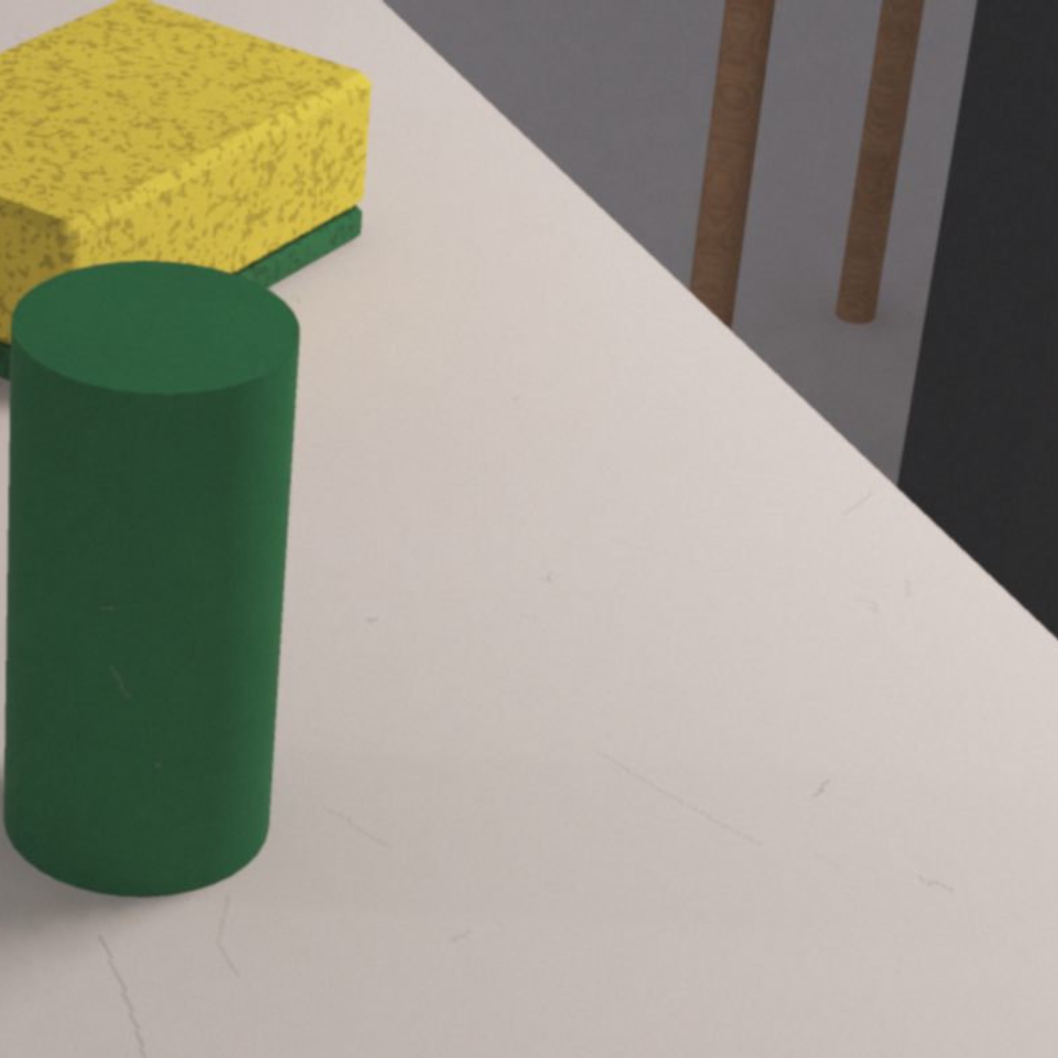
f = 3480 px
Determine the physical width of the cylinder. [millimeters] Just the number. 35
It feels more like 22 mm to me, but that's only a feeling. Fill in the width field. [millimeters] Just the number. 35
